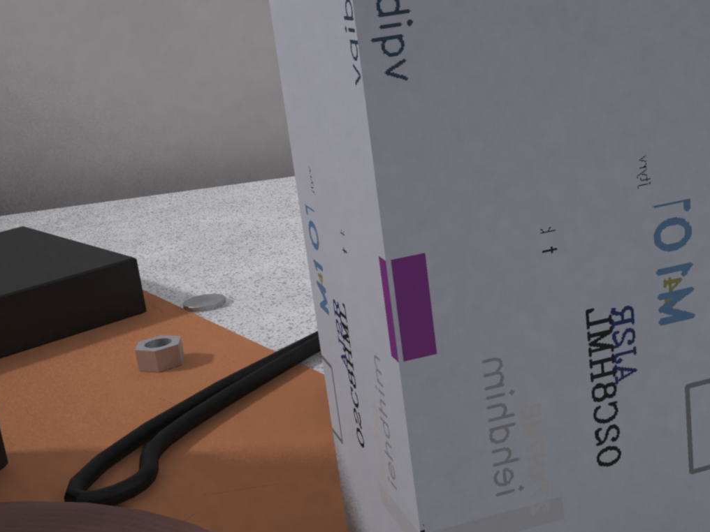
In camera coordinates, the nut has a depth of 43.1 cm.
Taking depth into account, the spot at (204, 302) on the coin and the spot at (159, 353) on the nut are 7.7 cm apart.
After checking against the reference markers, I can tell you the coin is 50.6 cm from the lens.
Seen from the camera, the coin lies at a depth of 50.6 cm.
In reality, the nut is 1.7 cm wide.
